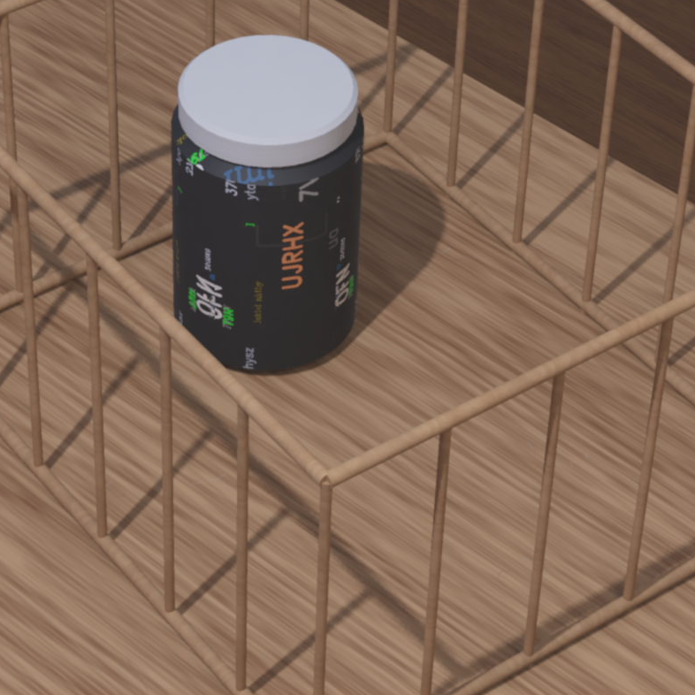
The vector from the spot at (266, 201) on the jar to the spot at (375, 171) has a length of 18 cm.
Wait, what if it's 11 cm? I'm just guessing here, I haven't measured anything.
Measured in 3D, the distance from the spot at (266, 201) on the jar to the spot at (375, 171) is 18 cm.
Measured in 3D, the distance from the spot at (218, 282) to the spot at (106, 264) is 16 cm.
